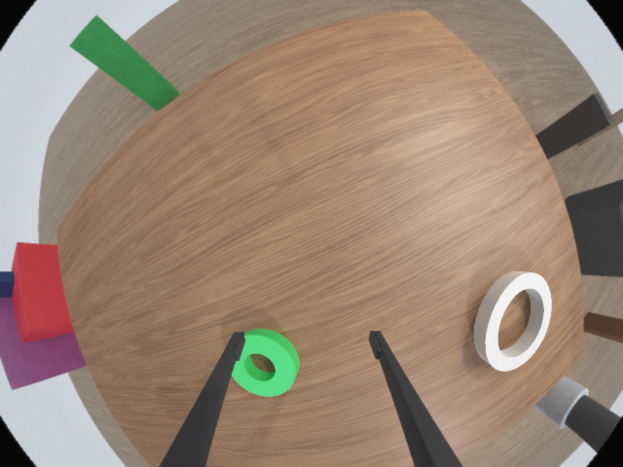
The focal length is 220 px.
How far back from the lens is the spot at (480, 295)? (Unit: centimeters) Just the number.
17.7
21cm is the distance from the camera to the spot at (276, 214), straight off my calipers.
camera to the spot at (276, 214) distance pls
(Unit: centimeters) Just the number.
21
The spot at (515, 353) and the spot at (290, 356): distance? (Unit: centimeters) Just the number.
24.4
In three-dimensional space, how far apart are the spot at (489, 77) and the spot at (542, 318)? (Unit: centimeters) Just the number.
31.6
